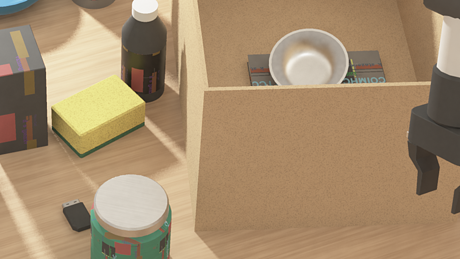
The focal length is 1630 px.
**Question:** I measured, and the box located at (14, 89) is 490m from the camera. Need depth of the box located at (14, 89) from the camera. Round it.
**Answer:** Roughly 1.8m. The 490m figure must have the wrong number or unit.

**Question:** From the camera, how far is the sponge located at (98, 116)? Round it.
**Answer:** 1.9m

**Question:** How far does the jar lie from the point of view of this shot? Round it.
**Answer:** 1.7m

